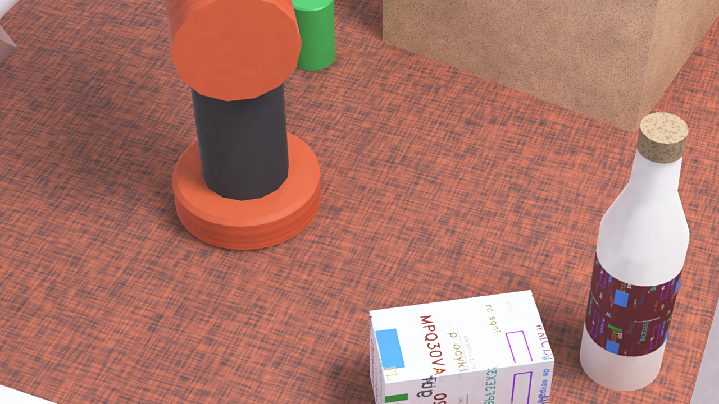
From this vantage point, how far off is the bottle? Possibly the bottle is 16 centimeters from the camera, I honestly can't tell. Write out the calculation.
Actual size ~ 5.9 cm
Endpoints: (597, 242), (684, 260)
Size in pixels = sqrt((684 - 597)**2 + (260 - 242)**2) = 89 px
Focal length ~ 1360 px
Distance = focal length * actual size / size in pixels = 1360 * 5.9 / 89 = 90.2 cm
